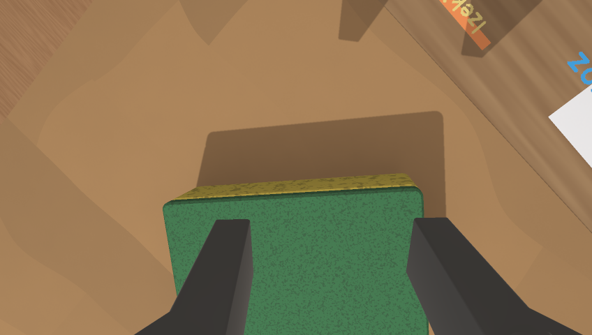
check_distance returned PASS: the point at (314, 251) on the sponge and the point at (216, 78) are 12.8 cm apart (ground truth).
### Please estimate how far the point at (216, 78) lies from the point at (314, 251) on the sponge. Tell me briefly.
Straight line: 12.8 cm.

